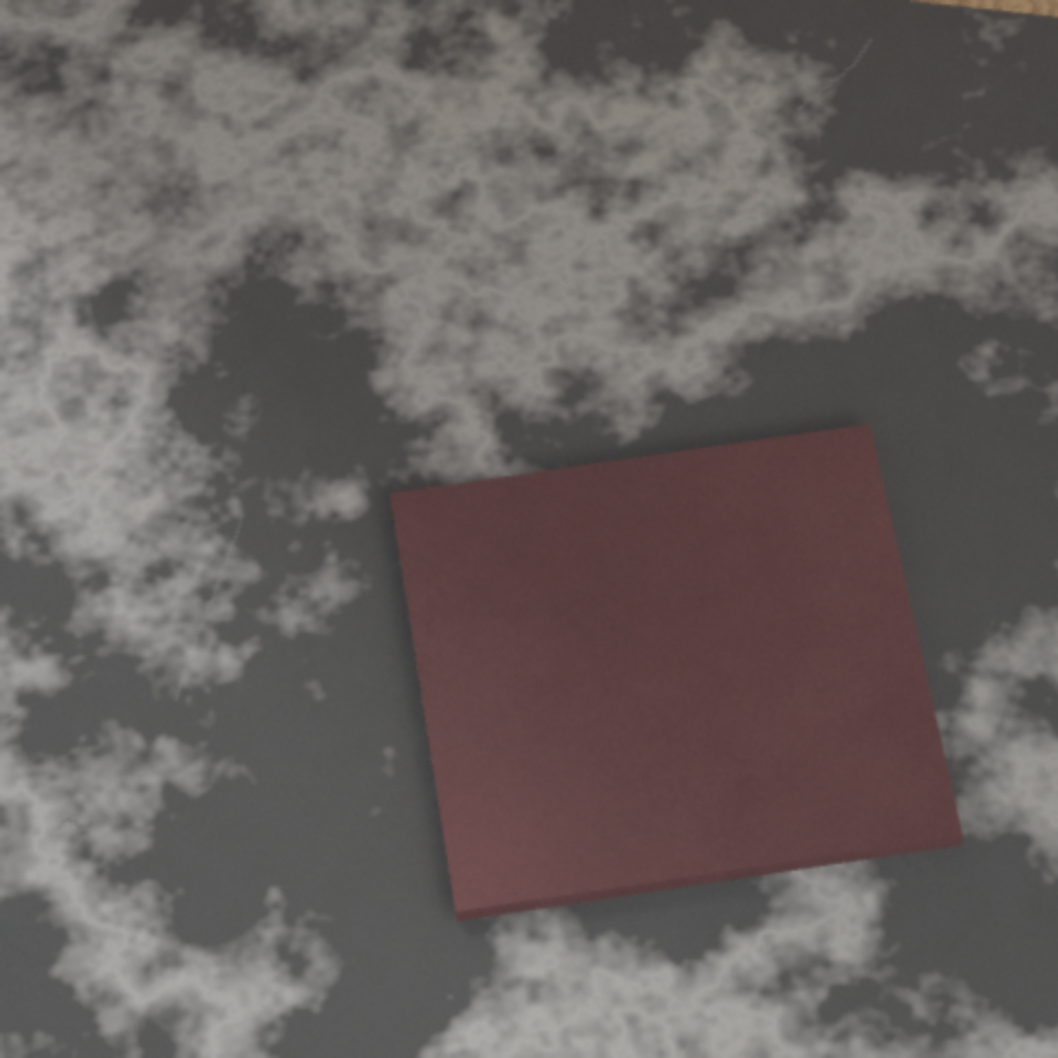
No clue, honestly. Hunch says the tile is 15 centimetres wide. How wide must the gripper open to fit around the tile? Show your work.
Depth ≈ 72.9 cm
Opposite edges: (424, 707), (916, 632)
Apparent size = √((916 − 424)² + (707 − 632)²) = 498 px
Focal length ≈ 4880 px
Real size = depth × apparent size ÷ focal length = 72.9 × 498 ÷ 4880 = 7.4 cm
